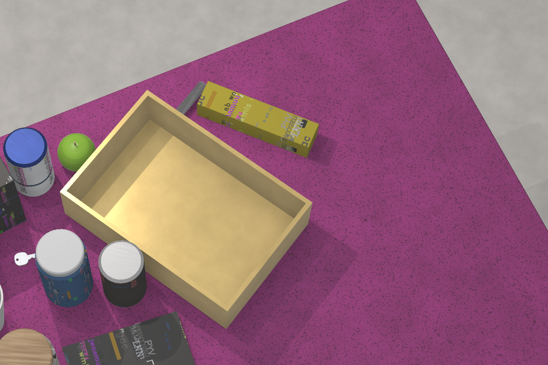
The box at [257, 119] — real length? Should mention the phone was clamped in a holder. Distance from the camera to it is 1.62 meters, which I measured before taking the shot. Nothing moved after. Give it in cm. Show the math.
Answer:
Depth ≈ 162.0 cm, as given
Opposite edges: (200, 97), (314, 141)
Size in the image = √((314 - 200)² + (141 - 97)²) = 122 px
Focal length ≈ 1380 px
Actual size = depth · size in the image / focal length = 162.0 · 122 / 1380 = 14.3 cm
